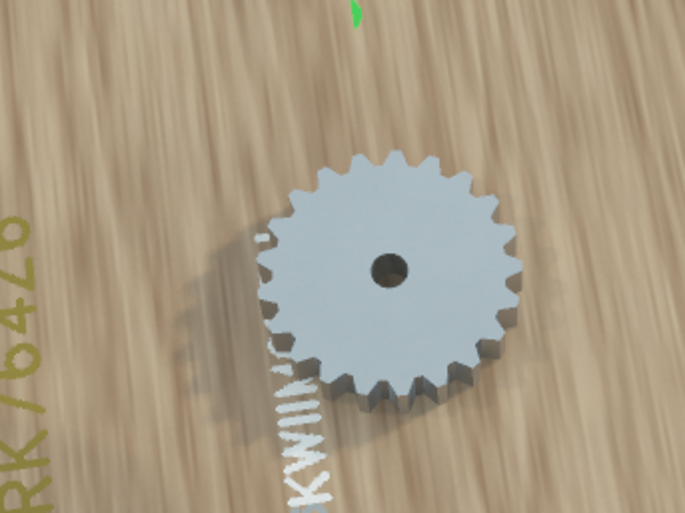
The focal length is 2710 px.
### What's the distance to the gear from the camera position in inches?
20.9 inches.

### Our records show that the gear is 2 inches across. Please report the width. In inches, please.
2 inches.

